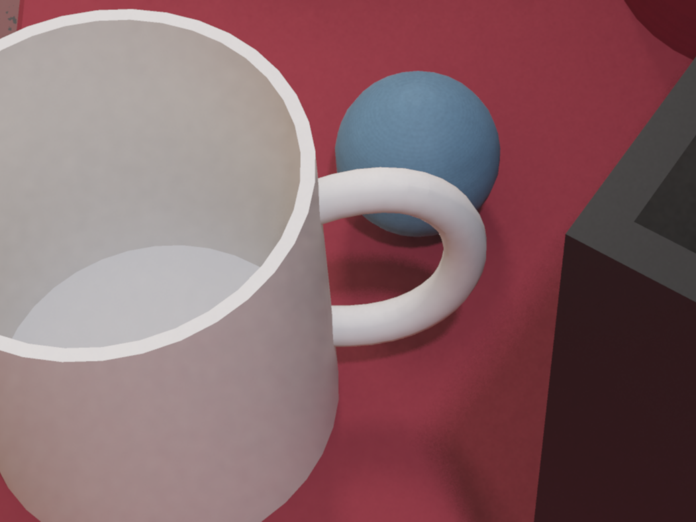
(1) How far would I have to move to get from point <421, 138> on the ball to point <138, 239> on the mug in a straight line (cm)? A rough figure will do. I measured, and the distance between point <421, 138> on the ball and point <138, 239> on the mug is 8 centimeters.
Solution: 8
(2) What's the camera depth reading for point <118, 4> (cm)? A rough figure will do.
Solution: 49
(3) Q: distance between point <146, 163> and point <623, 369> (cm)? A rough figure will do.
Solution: 18
